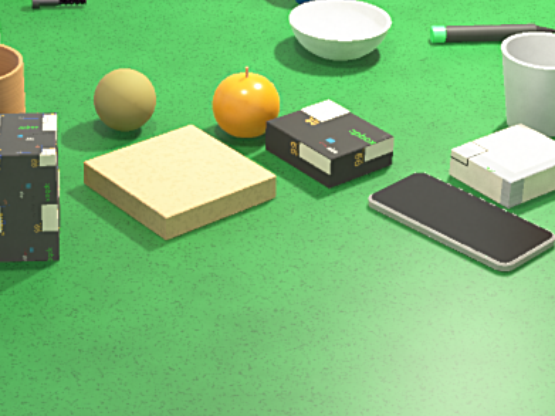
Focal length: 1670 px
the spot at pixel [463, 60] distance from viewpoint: 5.5ft
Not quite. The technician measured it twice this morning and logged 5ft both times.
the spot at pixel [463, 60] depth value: 5ft
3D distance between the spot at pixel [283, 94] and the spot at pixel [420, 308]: 1.1ft
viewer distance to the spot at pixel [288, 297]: 3.9ft
